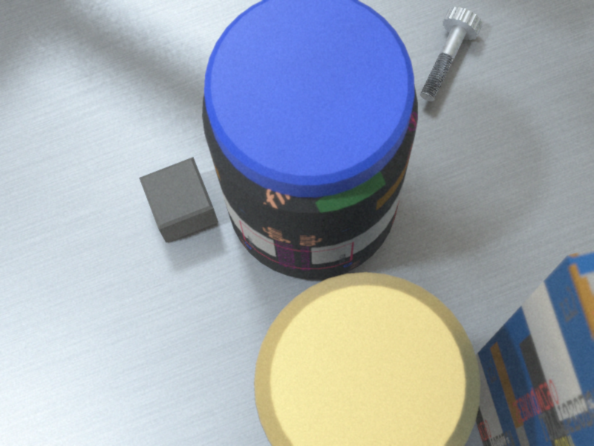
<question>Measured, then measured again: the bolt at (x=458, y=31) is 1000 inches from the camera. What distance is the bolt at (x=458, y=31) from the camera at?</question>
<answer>That 1000 inches doesn't fit this picture. I'd estimate 16 inches.</answer>
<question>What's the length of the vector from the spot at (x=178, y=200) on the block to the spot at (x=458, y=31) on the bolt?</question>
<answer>4.9 inches</answer>
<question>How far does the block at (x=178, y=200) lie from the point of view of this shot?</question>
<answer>15 inches</answer>
